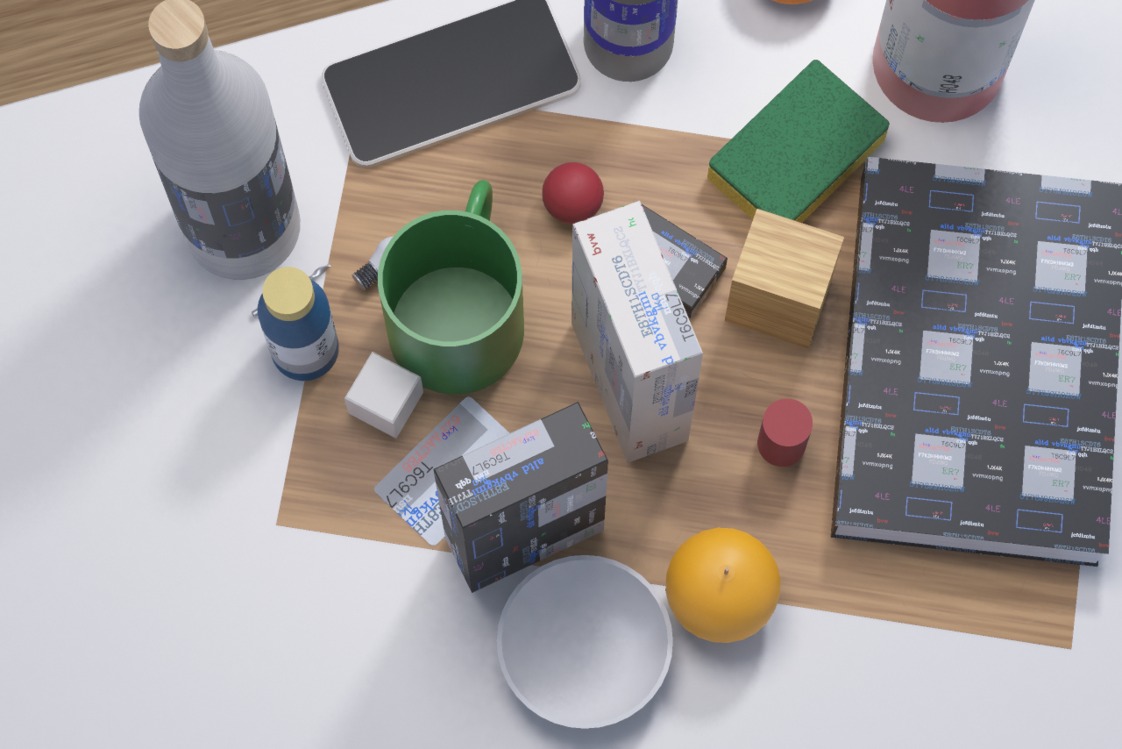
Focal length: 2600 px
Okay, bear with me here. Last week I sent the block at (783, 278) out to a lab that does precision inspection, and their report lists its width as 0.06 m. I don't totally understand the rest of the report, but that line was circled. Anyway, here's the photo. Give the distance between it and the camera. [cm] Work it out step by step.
Physical size = 6.0 cm, as given
Edges: (738, 263), (826, 293)
Size in pixels = √((826 − 738)² + (293 − 263)²) = 93 px
Depth = focal length × physical size / size in pixels = 2600 × 6.0 / 93 = 167.7 cm
